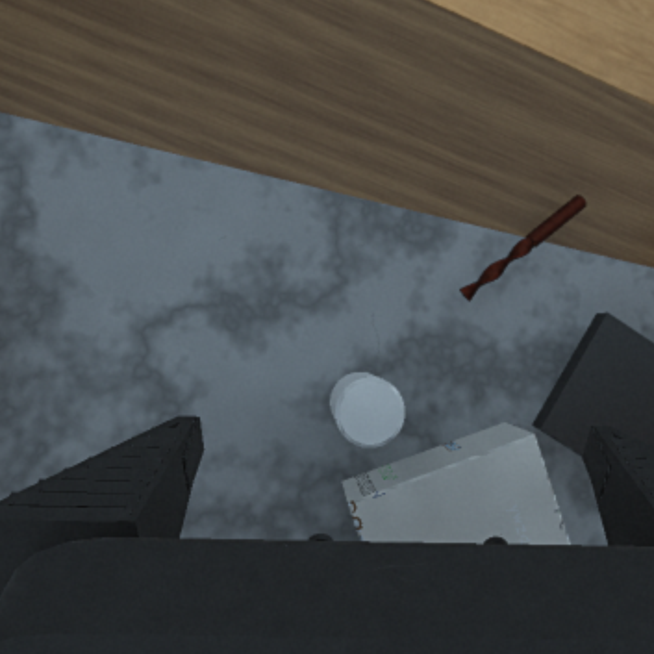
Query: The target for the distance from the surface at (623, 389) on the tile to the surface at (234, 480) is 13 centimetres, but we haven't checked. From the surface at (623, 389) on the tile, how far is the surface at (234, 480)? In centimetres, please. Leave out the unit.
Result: 15
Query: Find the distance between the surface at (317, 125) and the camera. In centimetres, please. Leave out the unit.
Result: 24
